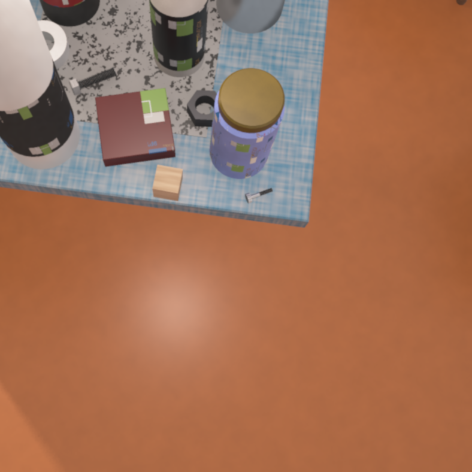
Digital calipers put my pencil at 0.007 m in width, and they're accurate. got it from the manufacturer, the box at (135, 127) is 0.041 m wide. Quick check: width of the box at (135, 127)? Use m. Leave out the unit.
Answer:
0.041
